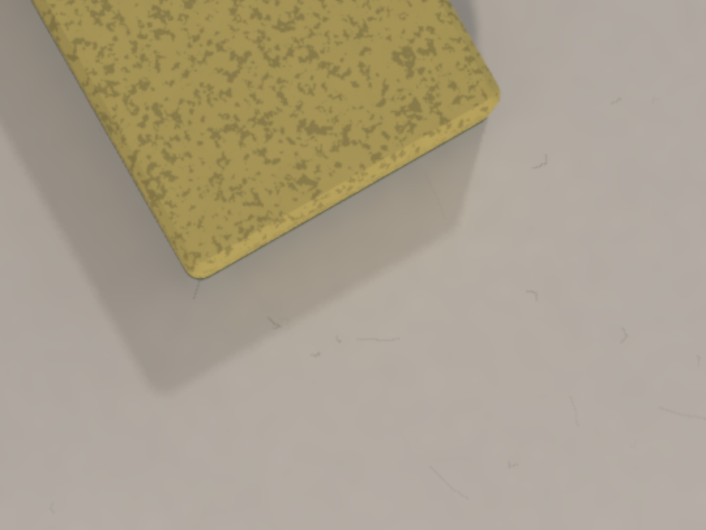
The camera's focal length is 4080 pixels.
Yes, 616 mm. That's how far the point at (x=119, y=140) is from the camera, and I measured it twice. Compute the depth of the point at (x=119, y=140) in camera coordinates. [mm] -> 616
